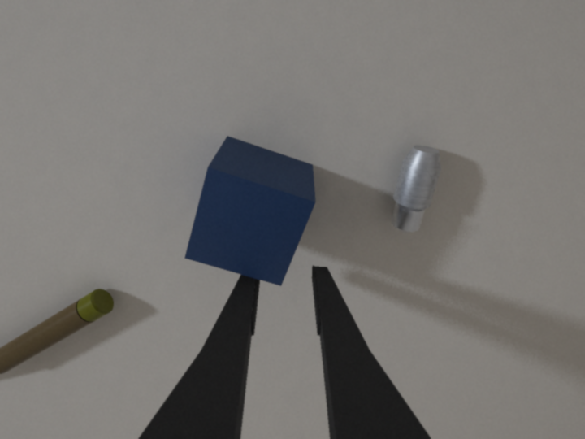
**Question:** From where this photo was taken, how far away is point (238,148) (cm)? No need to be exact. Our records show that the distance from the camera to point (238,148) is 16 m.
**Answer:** 16 m can't be right. It looks like about 16 centimetres.

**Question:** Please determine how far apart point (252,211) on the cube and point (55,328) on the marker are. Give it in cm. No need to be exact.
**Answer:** 14 centimetres.

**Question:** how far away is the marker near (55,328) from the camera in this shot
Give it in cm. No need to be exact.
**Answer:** 21 centimetres.

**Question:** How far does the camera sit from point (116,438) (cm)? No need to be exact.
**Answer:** 27 centimetres.

